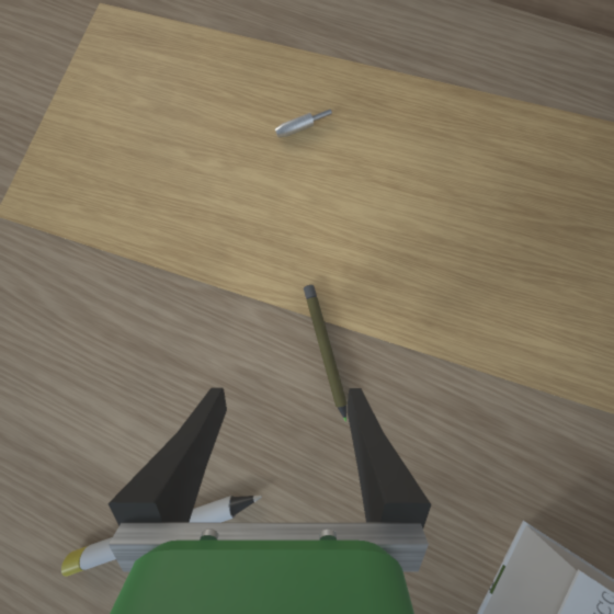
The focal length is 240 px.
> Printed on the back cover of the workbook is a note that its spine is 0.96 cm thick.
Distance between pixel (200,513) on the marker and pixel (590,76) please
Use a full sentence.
The Euclidean distance from pixel (200,513) on the marker to pixel (590,76) measures 45.9 cm.
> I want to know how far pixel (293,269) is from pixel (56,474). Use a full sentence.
The direct distance between pixel (293,269) and pixel (56,474) works out to 23.6 cm.
